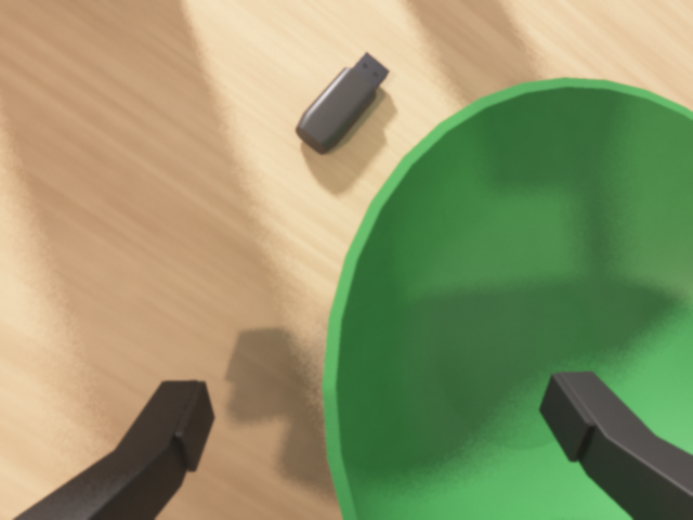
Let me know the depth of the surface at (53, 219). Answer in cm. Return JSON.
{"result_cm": 11.6}
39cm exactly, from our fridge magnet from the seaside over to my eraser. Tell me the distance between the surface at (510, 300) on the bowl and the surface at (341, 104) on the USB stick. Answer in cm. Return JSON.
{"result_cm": 10}
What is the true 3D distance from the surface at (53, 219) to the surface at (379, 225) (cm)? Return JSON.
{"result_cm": 10.7}
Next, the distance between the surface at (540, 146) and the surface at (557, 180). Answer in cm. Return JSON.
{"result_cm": 1.9}
